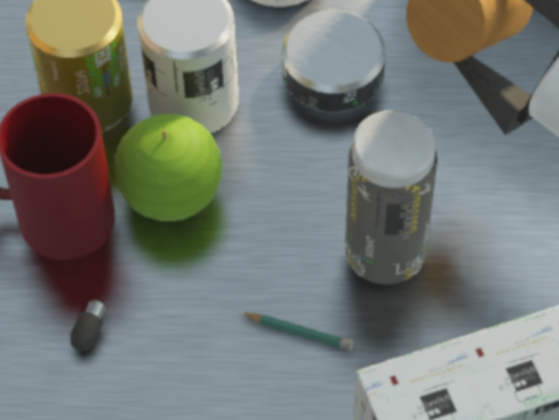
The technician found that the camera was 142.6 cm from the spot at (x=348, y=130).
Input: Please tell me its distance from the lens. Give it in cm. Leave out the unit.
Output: 142.6
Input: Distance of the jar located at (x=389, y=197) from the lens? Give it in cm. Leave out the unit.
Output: 123.1
